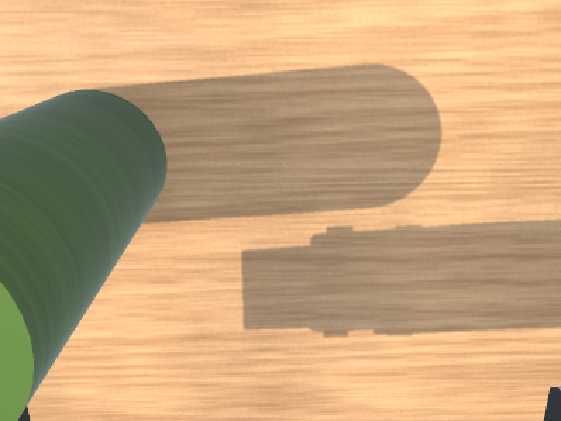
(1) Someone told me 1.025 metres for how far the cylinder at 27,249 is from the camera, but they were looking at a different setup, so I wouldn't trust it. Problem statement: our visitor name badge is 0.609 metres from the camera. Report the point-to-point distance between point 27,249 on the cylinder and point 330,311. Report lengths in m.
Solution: 0.088 metres
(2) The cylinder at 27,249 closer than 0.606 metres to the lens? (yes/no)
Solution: yes
